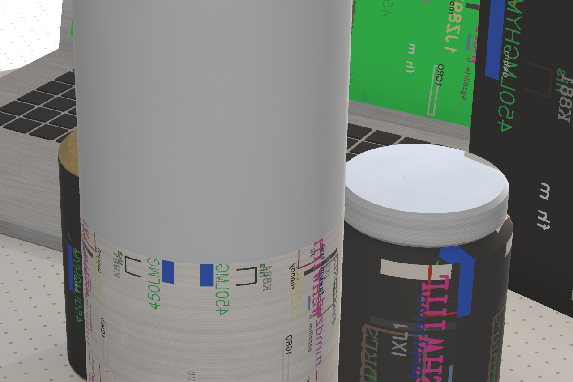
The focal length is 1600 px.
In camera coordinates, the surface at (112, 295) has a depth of 51 cm.
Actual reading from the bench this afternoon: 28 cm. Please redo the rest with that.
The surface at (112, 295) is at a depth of 28 cm.
